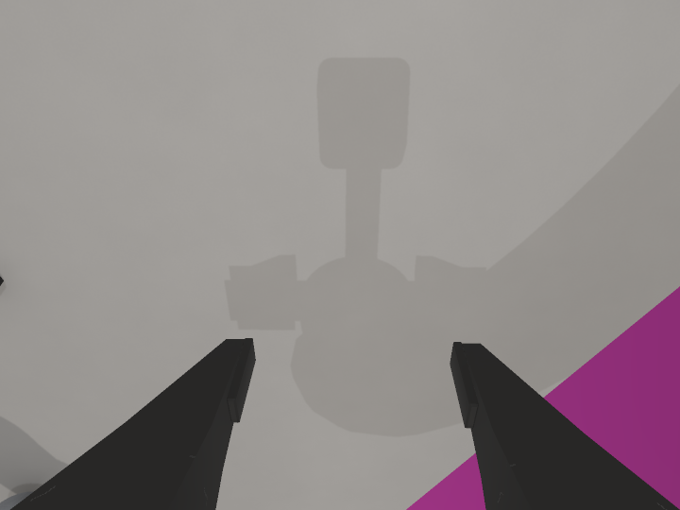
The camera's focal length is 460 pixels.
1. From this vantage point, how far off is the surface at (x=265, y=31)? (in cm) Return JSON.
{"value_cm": 17.4}
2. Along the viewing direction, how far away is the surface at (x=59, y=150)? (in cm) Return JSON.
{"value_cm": 19.9}
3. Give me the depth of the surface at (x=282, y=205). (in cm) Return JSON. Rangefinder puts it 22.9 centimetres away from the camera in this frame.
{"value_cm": 22.9}
